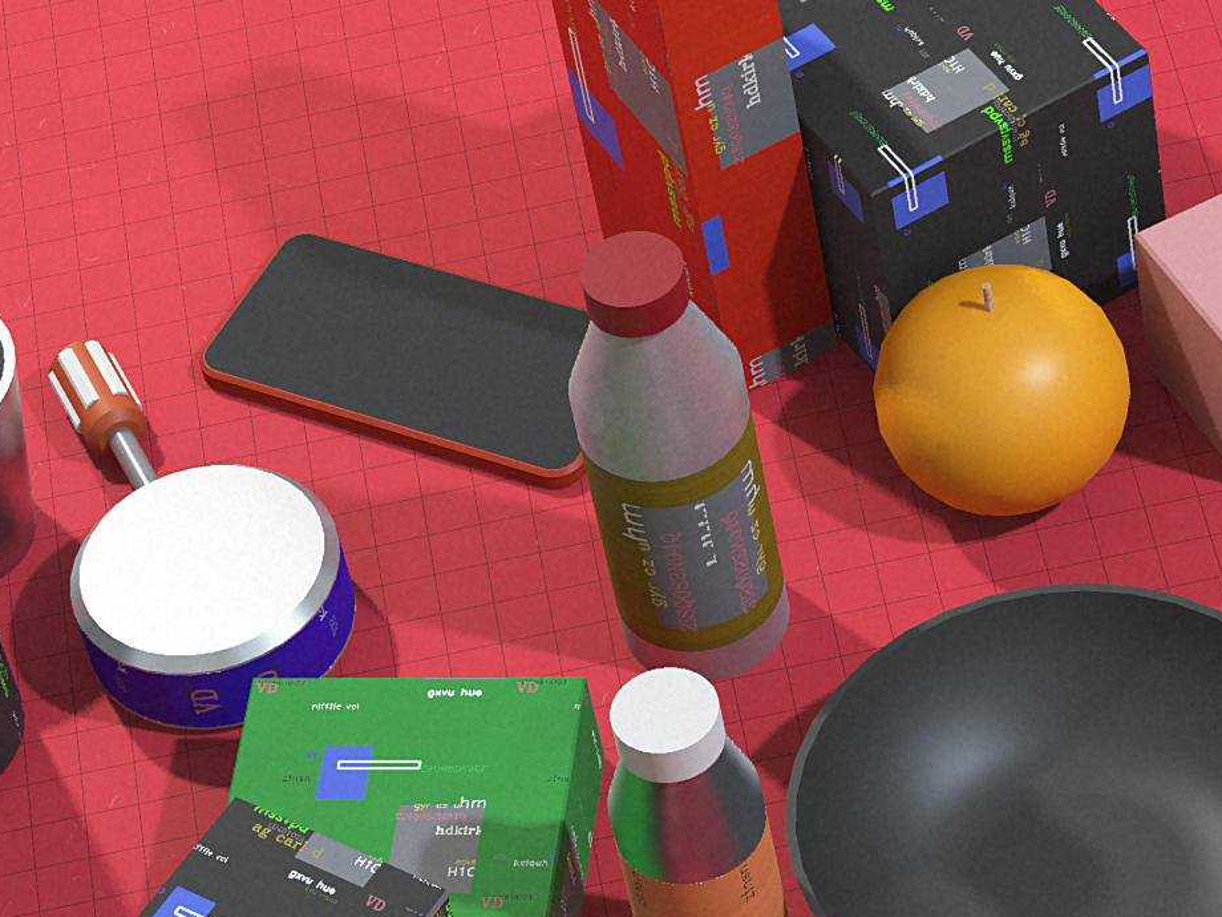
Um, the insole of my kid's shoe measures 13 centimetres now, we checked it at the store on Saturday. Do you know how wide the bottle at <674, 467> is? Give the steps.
Distance ≈ 158.3 cm
Endpoints: (585, 473), (756, 439)
Size in the image = √((756 − 585)² + (473 − 439)²) = 174 px
Focal length ≈ 5390 px
Real size = distance × size in the image ÷ focal length = 158.3 × 174 ÷ 5390 = 5.1 cm
